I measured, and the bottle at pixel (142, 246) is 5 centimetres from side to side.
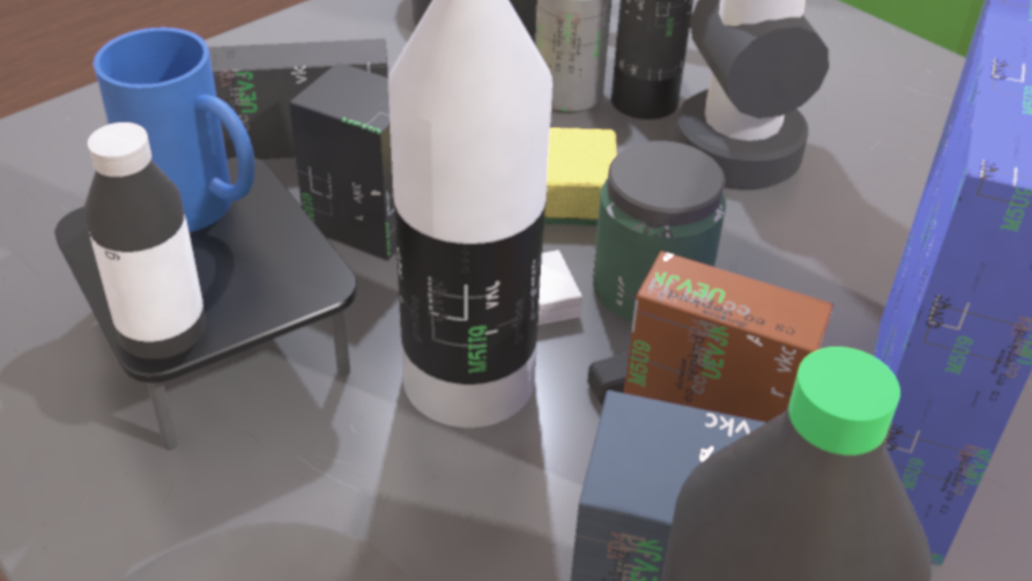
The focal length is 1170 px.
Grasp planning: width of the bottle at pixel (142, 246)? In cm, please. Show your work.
Physical span = 5.0 cm (given)
Answer: 5.0 cm
